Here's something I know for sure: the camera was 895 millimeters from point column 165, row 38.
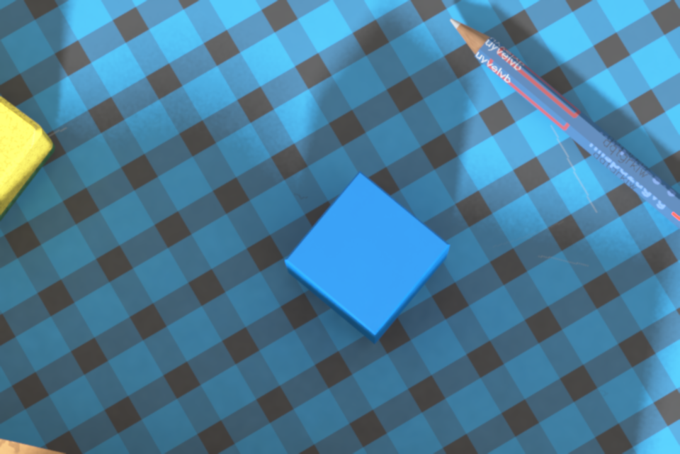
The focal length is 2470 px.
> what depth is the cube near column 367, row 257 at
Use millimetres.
843 millimeters.
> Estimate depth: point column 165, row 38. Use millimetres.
895 millimeters.
